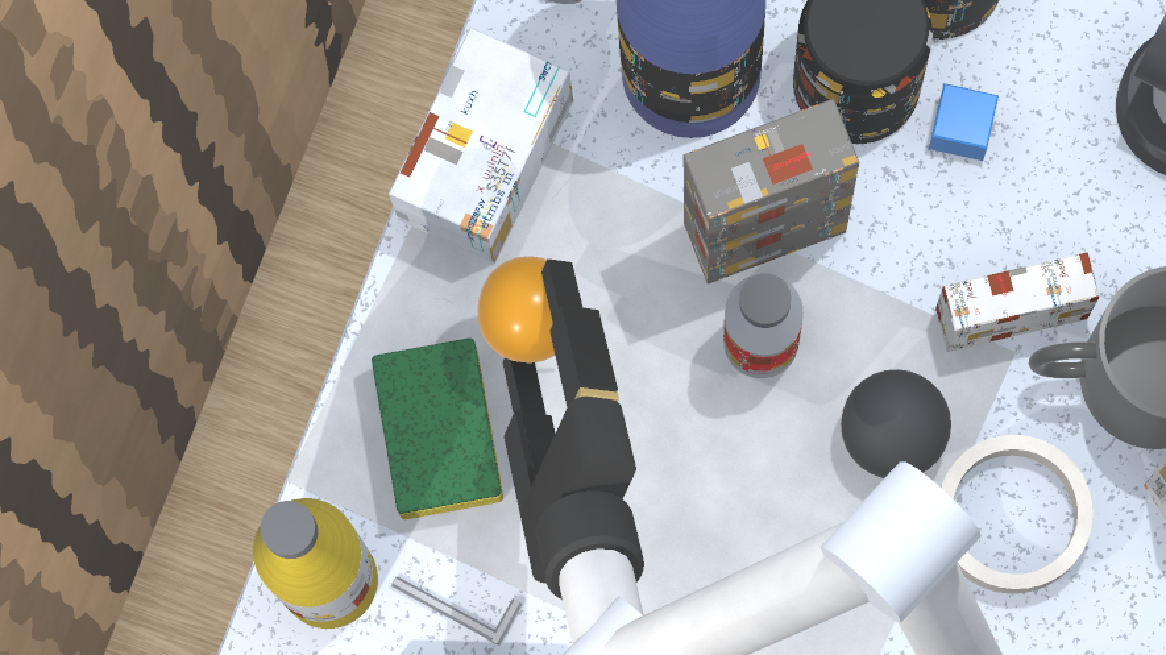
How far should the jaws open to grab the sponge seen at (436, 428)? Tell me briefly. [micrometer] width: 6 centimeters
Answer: 6 centimeters
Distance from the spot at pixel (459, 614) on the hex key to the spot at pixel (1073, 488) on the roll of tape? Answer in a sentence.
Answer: It comes to 36 centimeters.
